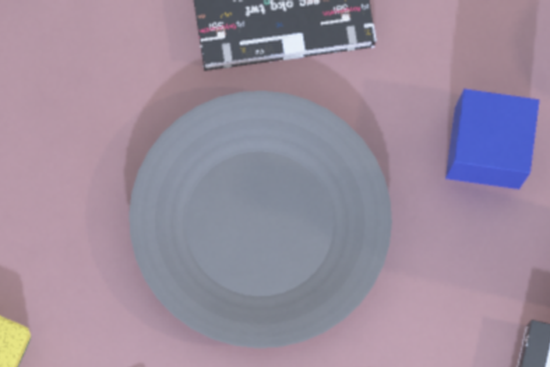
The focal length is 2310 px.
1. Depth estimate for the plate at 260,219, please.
1.65 meters
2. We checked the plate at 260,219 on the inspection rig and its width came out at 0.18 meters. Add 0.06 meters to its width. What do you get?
0.24 meters
